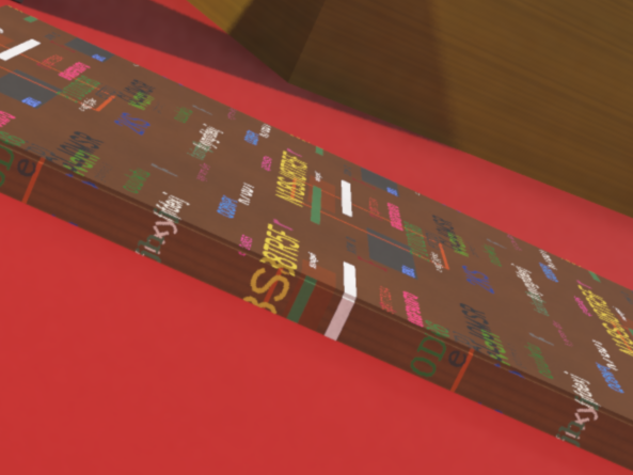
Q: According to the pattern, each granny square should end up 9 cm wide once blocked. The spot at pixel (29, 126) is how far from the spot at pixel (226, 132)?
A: 10 cm.
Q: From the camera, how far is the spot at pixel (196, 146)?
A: 37 cm.
